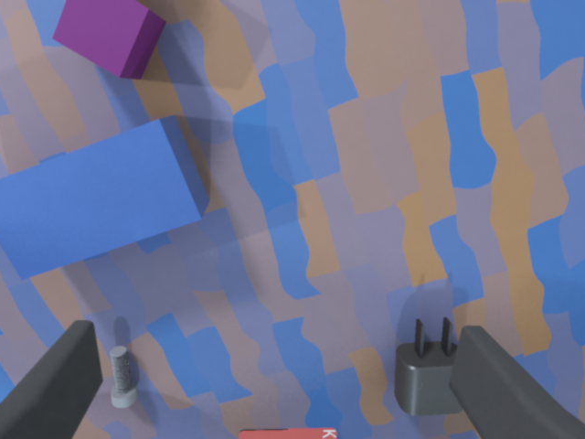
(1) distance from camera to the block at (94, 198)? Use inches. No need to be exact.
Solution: approx. 5 inches
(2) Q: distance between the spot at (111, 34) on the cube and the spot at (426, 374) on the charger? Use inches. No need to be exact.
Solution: approx. 7 inches
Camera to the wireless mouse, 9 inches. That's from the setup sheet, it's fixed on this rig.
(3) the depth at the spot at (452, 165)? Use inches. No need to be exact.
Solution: approx. 7 inches
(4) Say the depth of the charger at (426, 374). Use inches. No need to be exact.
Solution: approx. 7 inches
